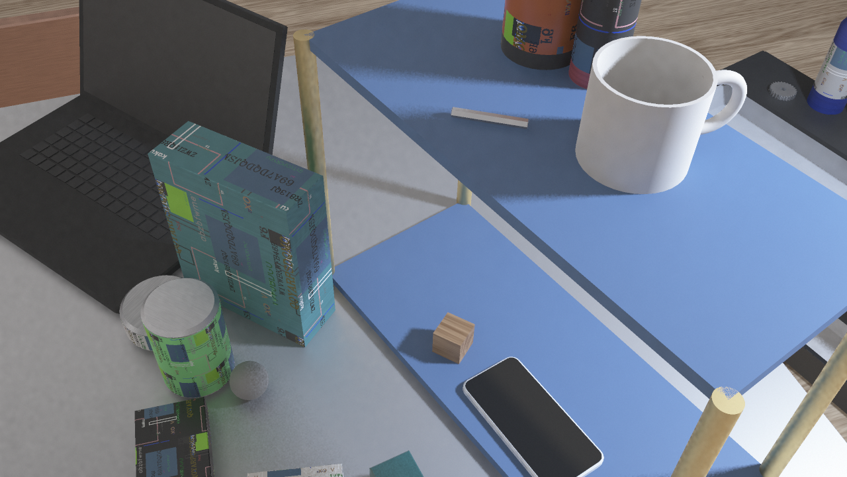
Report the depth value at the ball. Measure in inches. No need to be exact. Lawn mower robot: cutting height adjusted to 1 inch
32 inches.

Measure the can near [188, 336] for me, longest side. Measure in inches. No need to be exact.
5 inches.

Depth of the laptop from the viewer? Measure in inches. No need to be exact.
45 inches.

